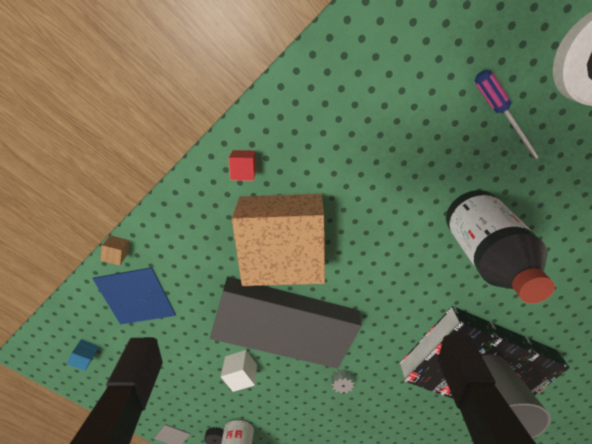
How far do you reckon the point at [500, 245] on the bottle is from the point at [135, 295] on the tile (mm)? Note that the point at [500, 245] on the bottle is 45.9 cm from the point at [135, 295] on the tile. 459 mm
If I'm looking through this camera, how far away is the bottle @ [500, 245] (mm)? ~353 mm
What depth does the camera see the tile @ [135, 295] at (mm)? ~522 mm
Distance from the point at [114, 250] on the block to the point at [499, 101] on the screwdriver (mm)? ~462 mm
